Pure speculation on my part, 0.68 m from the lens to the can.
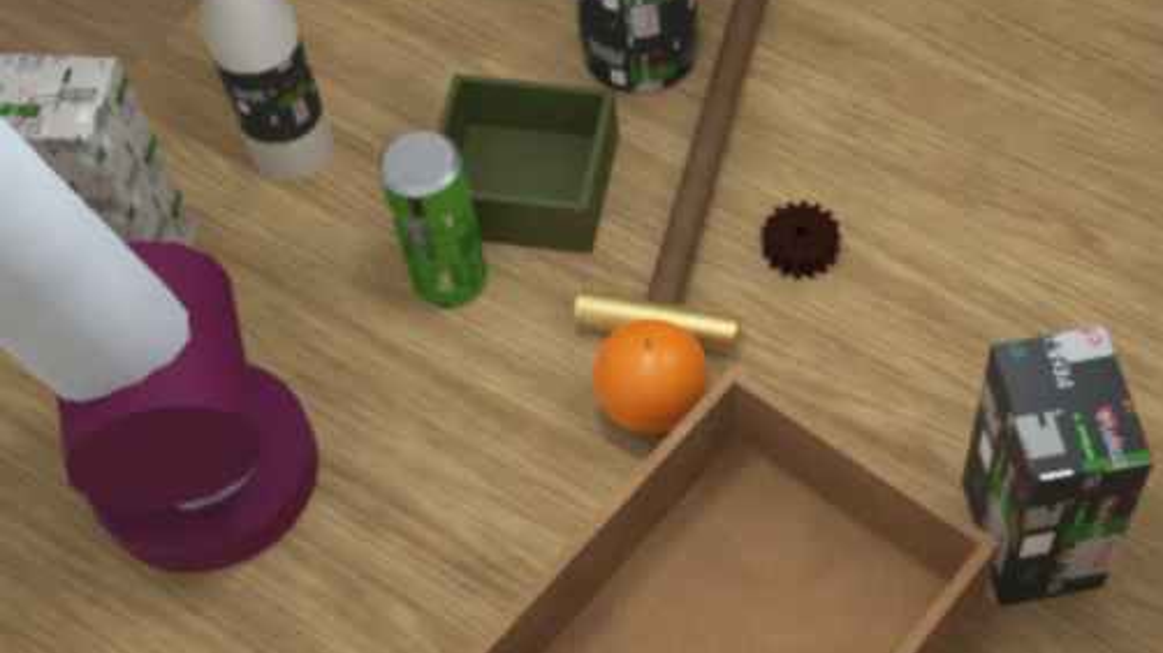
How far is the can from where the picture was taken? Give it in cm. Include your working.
Real span ≈ 4.9 cm
Edge pixels: (397, 230), (471, 208)
Span in the image = √((471 - 397)² + (230 - 208)²) = 77 px
Focal length ≈ 1710 px
Distance = focal length · real span / span in the image = 1710 · 4.9 / 77 = 108.8 cm
